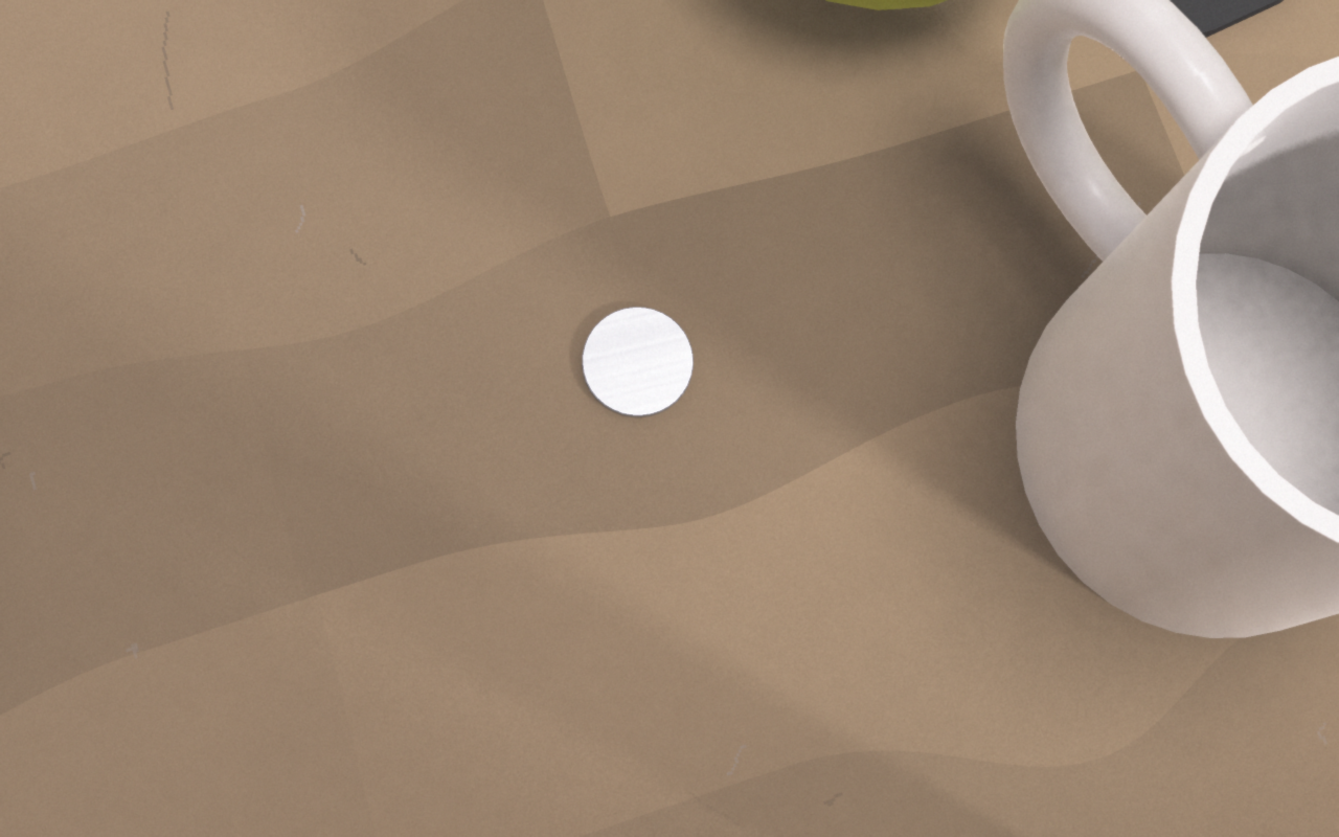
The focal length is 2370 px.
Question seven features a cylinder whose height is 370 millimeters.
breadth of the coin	18 millimeters
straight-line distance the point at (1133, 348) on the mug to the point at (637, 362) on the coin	103 millimeters
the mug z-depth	317 millimeters
